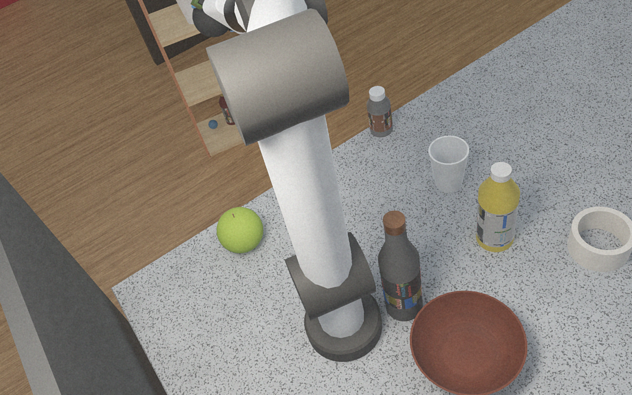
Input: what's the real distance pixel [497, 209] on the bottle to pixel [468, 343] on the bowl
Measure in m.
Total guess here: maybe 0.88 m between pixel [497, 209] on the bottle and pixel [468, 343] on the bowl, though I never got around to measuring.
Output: About 0.208 m.
